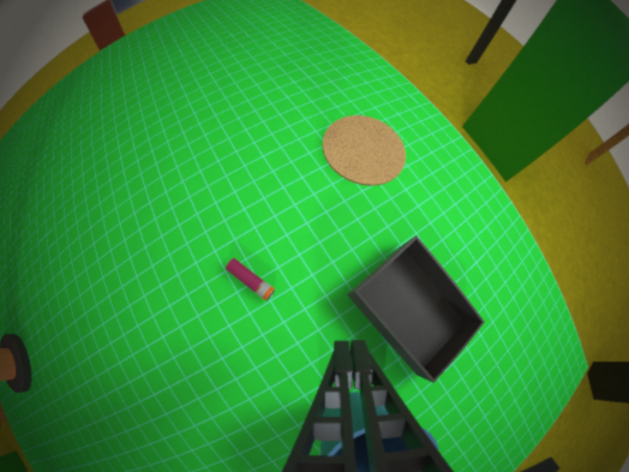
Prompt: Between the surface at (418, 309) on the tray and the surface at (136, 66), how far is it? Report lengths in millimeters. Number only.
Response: 588

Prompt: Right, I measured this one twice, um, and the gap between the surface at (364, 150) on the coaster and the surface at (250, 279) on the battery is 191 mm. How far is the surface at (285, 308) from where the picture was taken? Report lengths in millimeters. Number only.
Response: 241

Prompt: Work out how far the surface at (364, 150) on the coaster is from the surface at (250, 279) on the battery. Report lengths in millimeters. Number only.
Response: 191

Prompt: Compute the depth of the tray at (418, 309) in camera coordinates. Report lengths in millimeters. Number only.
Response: 244

